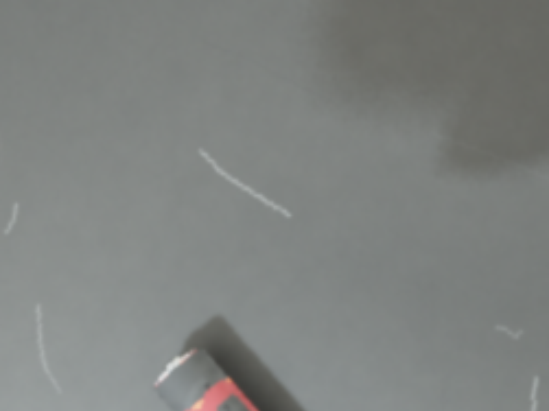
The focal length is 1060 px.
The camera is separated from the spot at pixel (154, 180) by 7.1 inches.
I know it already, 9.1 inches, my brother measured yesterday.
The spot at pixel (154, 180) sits 9.1 inches from the camera.
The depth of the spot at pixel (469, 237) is 8.6 inches.
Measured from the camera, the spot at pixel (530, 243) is 8.5 inches away.
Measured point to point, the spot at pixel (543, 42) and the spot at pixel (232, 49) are 2.5 inches apart.
